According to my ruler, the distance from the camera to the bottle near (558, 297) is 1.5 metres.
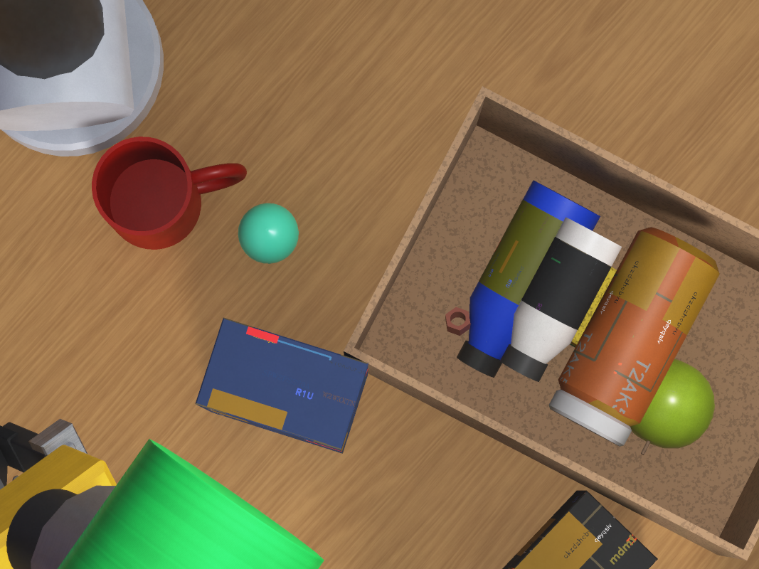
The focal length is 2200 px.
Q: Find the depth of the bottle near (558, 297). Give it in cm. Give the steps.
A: Distance: about 150.0 cm, as given
There's nothing to calculate: the depth is 150.0 cm.
